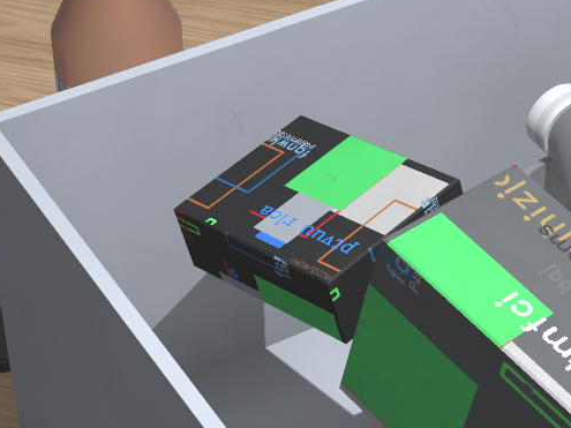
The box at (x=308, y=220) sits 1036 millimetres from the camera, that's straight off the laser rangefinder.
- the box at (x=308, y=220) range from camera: 1036 millimetres
